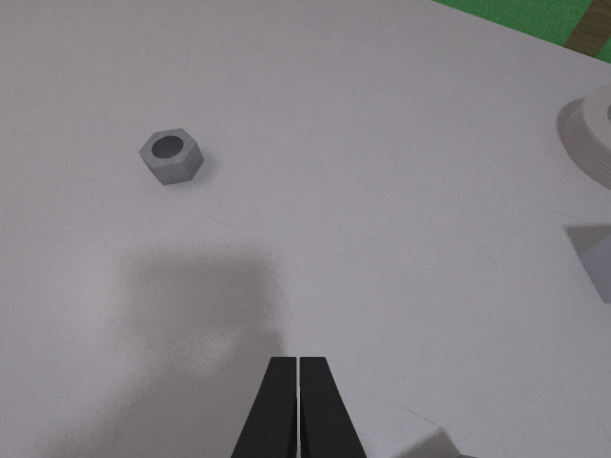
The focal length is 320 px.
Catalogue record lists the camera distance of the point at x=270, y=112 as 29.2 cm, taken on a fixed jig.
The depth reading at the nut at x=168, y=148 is 25.8 cm.
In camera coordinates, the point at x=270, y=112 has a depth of 29.2 cm.
